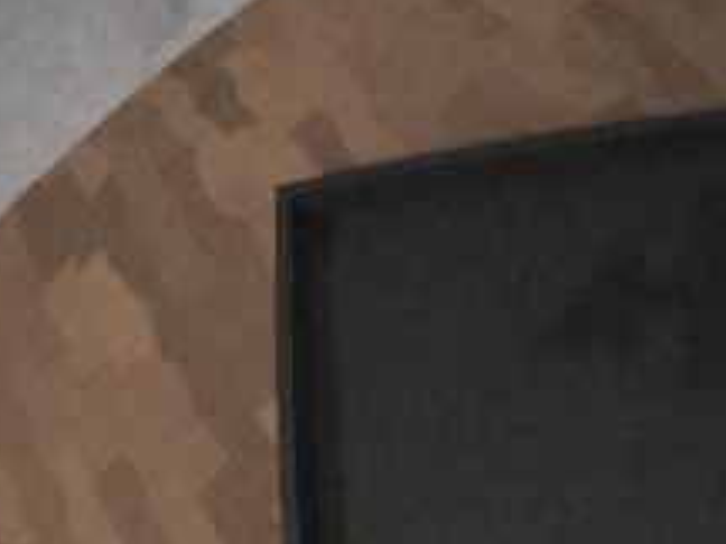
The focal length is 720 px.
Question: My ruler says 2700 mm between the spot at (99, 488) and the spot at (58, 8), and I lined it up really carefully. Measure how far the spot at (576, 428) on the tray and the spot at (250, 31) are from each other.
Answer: About 355 mm.

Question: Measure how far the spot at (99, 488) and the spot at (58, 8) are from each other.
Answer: 2700 mm.

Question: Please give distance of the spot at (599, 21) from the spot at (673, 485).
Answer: About 283 mm.

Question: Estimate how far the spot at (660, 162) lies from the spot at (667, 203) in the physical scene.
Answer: About 25 mm.

